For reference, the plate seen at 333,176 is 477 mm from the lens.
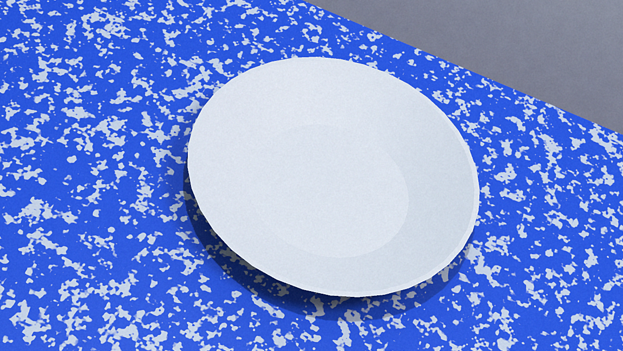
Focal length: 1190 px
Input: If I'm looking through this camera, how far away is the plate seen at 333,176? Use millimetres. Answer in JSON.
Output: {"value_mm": 477}
